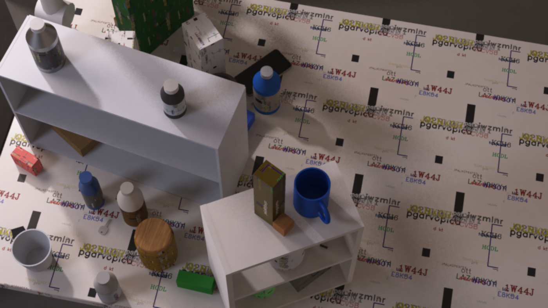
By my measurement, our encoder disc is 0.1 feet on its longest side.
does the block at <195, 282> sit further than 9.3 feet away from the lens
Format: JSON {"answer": false}
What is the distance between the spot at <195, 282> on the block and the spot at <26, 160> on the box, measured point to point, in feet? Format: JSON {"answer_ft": 1.7}
